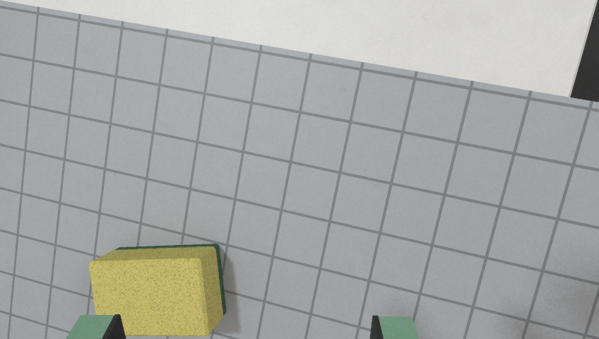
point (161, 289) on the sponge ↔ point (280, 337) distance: 96 mm
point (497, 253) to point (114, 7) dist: 321 mm
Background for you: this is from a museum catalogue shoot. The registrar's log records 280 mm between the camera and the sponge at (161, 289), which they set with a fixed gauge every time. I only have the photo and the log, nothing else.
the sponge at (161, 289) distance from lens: 280 mm
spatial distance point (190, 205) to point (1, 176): 164 mm
